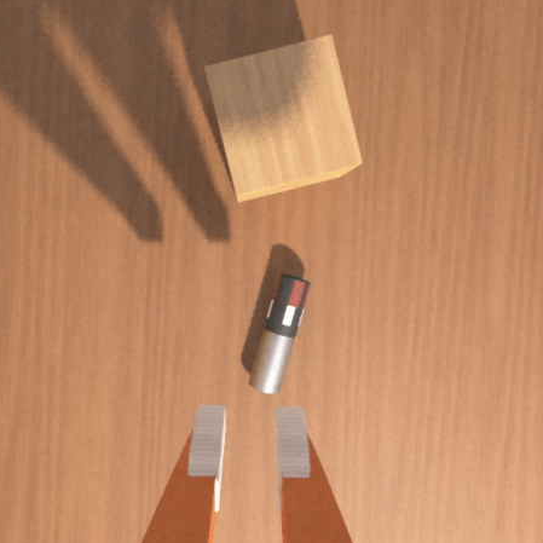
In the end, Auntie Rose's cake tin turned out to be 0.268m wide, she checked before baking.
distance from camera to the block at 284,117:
0.188m
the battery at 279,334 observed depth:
0.226m
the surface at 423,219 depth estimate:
0.24m
